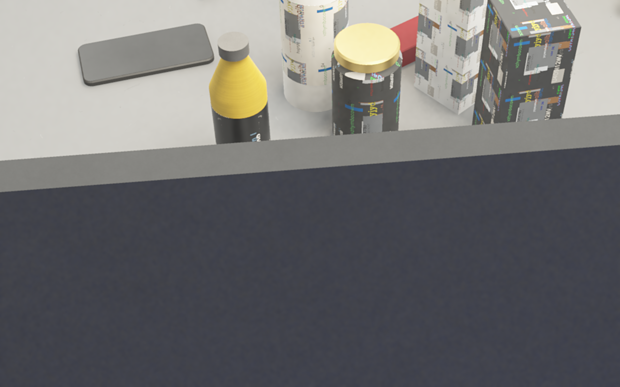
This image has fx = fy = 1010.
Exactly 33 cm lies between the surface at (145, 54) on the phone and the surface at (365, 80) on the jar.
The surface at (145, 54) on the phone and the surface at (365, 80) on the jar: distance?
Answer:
33 cm
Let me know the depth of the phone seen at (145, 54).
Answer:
123 cm
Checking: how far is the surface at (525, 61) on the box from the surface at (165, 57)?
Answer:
46.6 cm
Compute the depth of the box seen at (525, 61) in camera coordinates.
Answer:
96.1 cm
